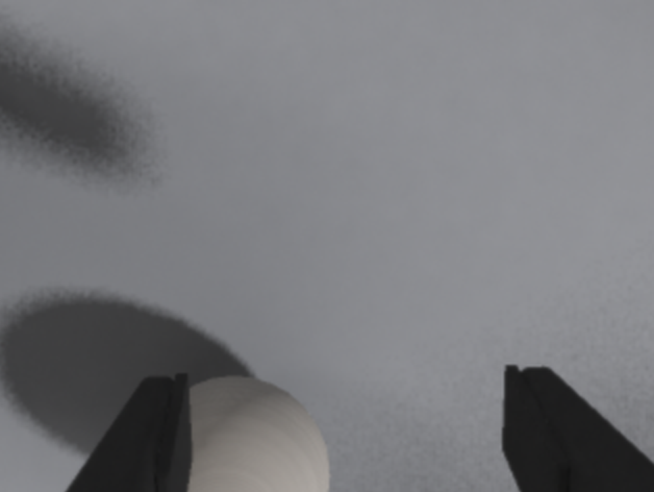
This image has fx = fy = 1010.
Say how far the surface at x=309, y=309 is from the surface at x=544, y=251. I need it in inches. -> about 2.2 inches
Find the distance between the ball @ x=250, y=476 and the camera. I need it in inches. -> about 8.2 inches
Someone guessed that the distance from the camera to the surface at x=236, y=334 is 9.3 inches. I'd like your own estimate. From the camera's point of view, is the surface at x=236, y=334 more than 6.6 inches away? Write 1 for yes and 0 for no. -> 1
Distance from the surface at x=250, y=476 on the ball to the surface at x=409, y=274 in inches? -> about 2.4 inches
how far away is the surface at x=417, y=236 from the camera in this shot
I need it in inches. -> about 9.3 inches
